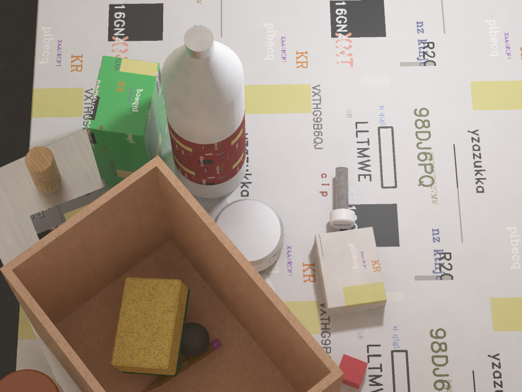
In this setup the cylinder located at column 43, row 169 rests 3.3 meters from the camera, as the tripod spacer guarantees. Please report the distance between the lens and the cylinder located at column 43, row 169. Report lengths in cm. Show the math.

Distance = 330.0 cm (your figure)
There's nothing to calculate: the depth is 330.0 cm.
